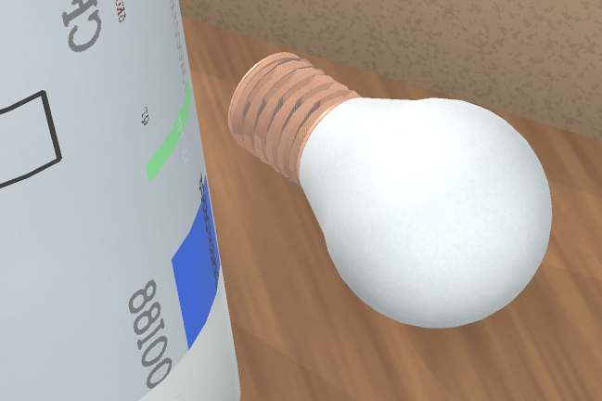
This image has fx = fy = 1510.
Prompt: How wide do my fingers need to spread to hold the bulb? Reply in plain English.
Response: The bulb: about 1.7 inches.

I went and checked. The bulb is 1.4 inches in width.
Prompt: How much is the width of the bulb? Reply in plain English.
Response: 1.4 inches, going by the figure you gave.

